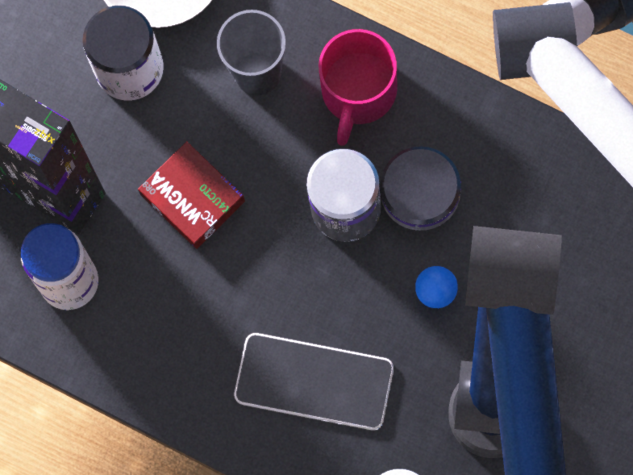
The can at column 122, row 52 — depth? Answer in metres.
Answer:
2.62 m
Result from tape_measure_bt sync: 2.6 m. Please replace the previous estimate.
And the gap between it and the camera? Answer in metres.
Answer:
2.6 m
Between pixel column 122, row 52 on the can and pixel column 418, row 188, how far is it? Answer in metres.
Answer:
0.34 m
